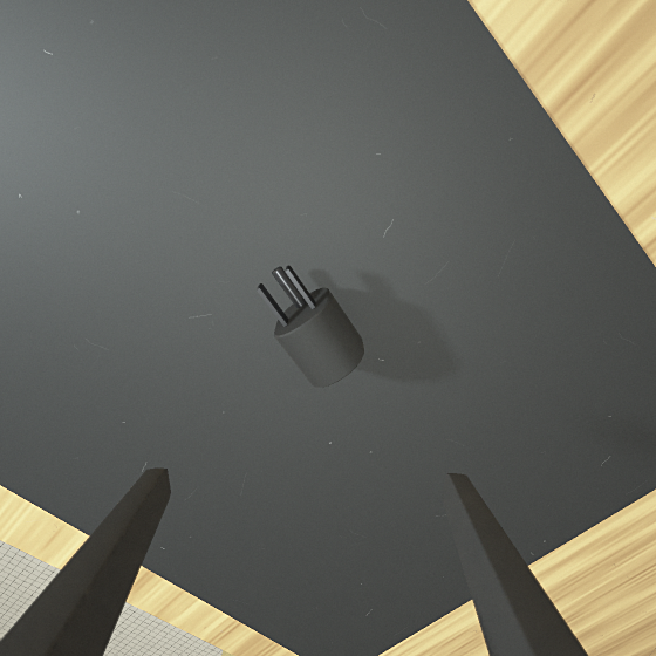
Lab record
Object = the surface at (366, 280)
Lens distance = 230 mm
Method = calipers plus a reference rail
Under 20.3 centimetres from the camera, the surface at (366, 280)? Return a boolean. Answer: false
